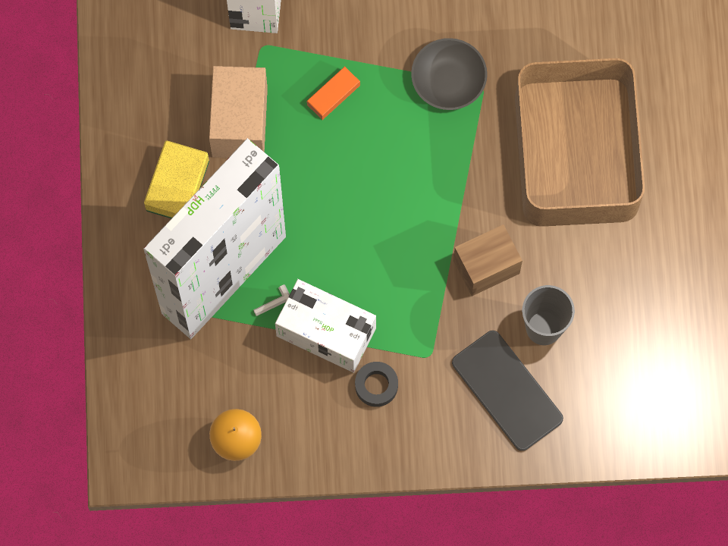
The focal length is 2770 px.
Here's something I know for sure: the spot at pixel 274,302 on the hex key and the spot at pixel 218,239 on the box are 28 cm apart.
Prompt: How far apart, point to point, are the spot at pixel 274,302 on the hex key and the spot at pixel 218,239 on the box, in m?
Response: 0.28 m.

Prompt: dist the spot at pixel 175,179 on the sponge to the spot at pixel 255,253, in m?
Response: 0.16 m.

